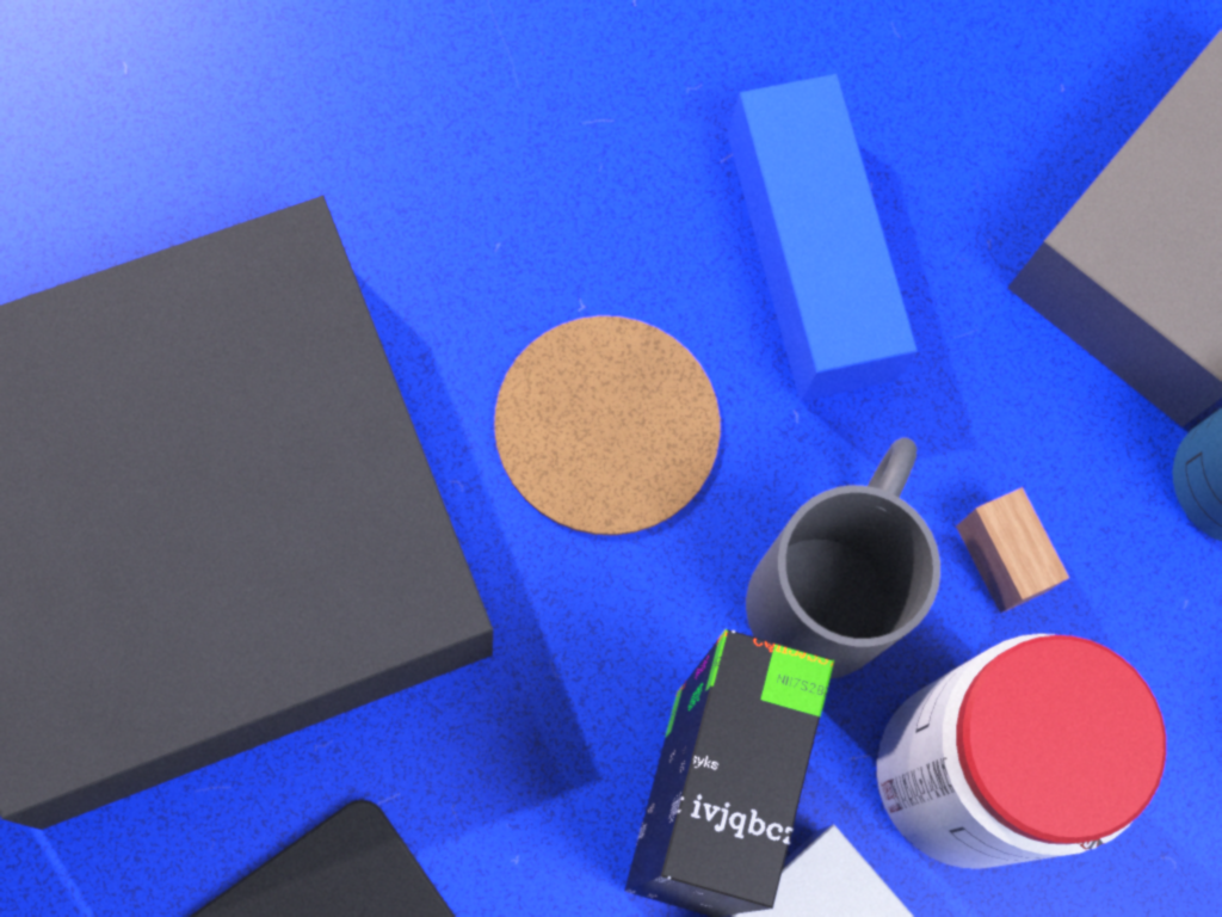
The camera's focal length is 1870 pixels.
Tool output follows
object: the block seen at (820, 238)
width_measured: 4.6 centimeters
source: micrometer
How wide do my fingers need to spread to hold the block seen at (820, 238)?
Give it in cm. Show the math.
Physical size = 4.6 cm (given)
No estimate is needed, so the answer is 4.6 cm.
